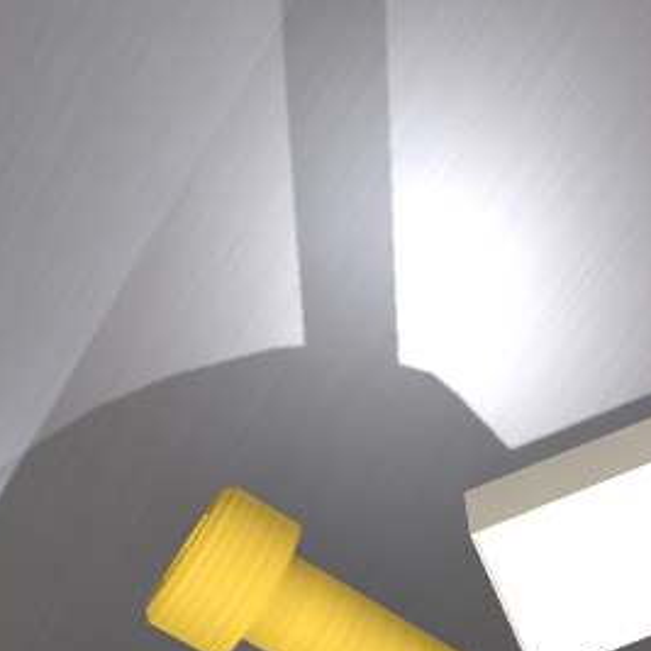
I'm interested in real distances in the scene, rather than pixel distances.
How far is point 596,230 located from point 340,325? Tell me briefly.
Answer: Taking depth into account, point 596,230 and point 340,325 are 4.5cm apart.
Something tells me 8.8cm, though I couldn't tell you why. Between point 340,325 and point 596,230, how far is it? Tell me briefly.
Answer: Straight-line distance, point 596,230 to point 340,325: 4.5cm.
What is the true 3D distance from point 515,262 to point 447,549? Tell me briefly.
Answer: Taking depth into account, point 515,262 and point 447,549 are 5.4cm apart.
